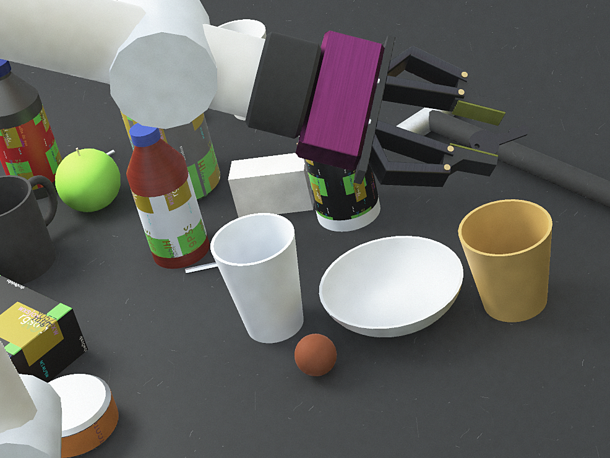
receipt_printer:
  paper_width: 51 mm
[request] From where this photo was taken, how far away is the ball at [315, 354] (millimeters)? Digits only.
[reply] 1294
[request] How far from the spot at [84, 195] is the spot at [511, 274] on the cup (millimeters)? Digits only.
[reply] 540
